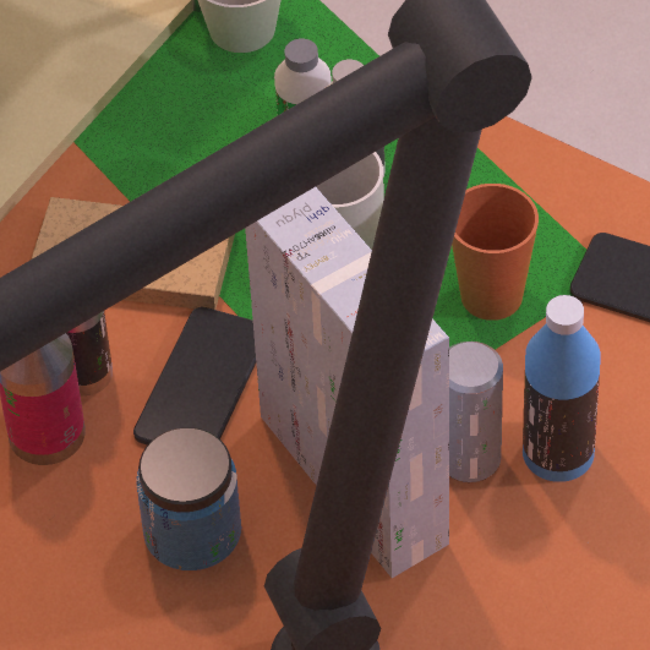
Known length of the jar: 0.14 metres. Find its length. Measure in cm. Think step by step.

Actual span ≈ 14.0 cm (as stated)
There's nothing to calculate: the length is 14.0 cm.
